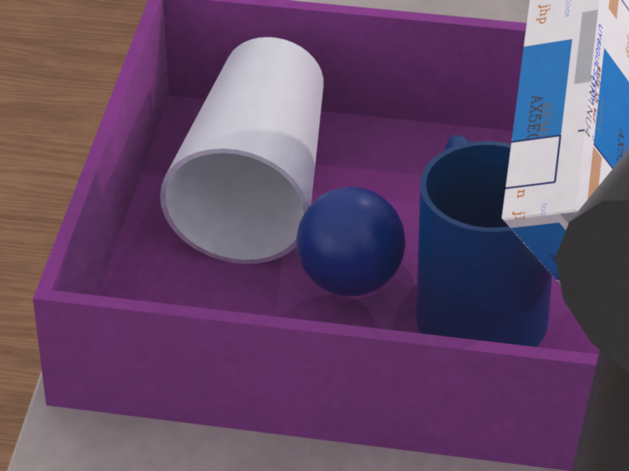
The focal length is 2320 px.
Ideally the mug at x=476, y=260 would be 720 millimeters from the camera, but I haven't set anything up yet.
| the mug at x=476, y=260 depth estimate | 1141 millimeters |
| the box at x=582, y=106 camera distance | 1093 millimeters |
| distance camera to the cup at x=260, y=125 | 1214 millimeters |
